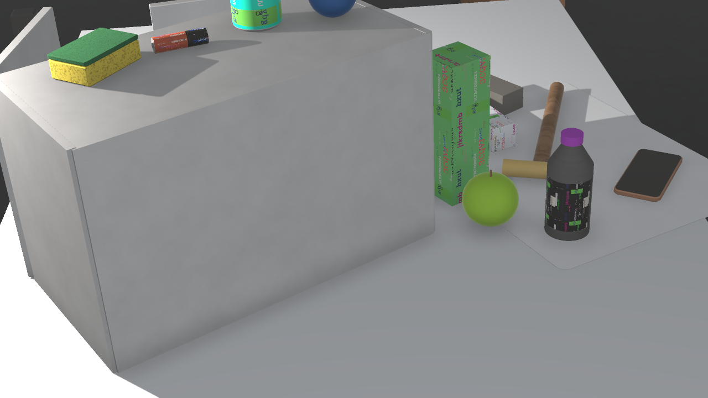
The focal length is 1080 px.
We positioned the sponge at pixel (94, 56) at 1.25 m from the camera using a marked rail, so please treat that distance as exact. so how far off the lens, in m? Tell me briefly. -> 1.25 m, as you mentioned.
